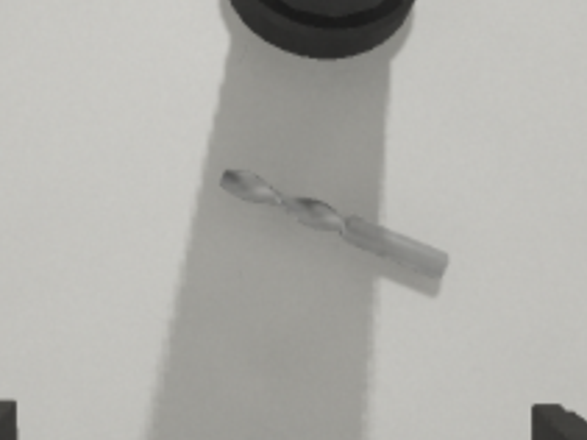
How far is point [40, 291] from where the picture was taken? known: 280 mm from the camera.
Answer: 280 mm.
